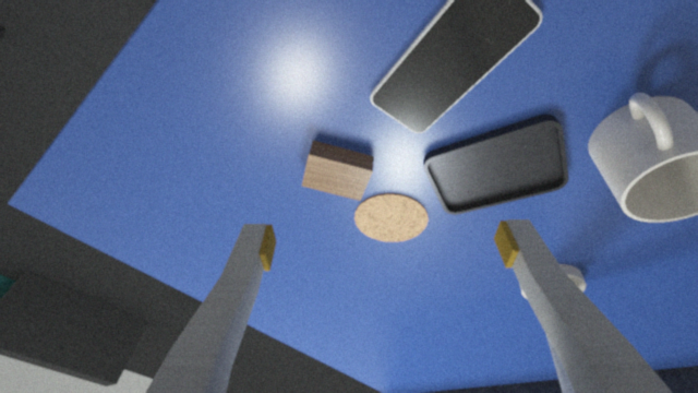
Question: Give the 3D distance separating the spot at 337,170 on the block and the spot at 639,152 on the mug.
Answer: 28 centimetres

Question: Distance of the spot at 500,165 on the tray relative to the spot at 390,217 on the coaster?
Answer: 15.5 centimetres

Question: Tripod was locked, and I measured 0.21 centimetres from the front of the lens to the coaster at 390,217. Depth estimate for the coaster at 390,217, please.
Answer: About 47.3 centimetres, going by the photo. Is 0.21 centimetres a typo?

